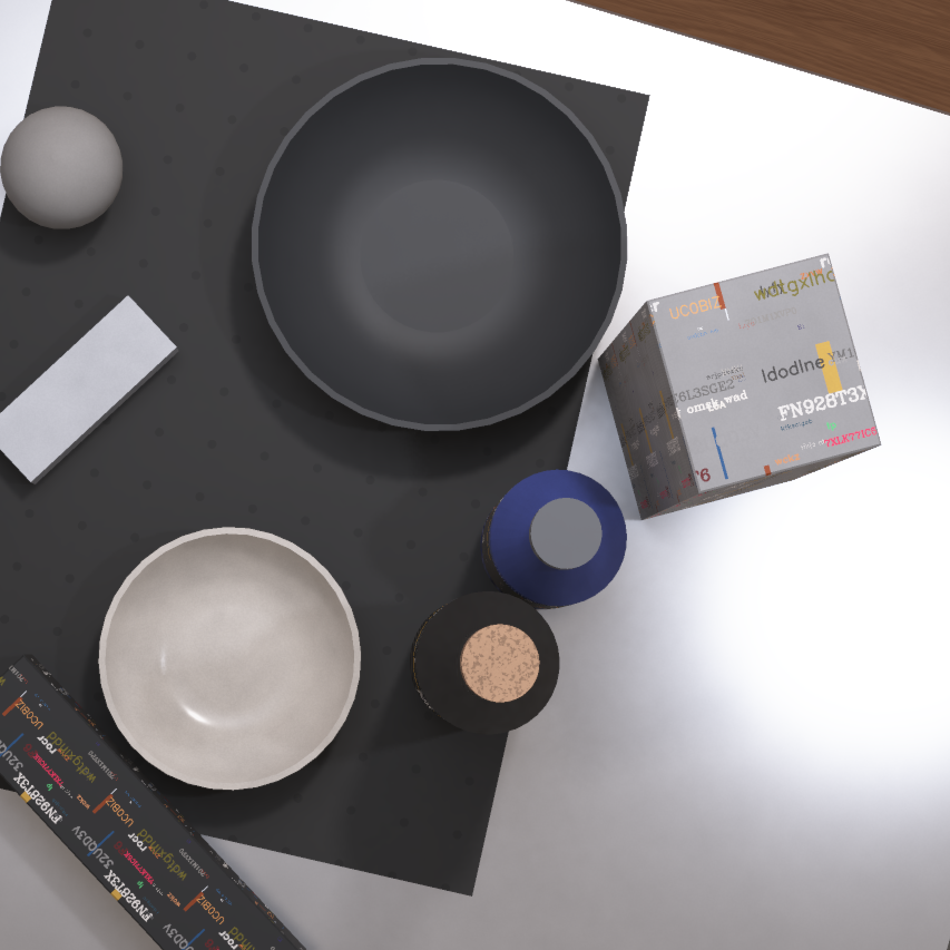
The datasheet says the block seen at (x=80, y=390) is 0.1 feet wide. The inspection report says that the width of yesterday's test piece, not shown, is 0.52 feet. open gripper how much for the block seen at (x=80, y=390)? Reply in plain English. 0.1 feet, as you mentioned.
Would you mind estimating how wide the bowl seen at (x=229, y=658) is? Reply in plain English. 0.3 feet wide.
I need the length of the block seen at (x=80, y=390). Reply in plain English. It's 0.3 feet long.
